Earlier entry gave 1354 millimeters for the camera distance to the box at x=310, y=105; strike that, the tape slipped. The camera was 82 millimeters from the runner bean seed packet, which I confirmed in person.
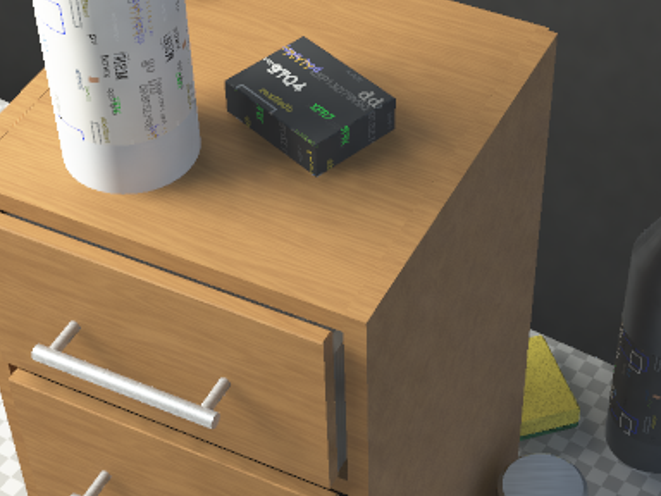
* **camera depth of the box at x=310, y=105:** 1033 millimeters
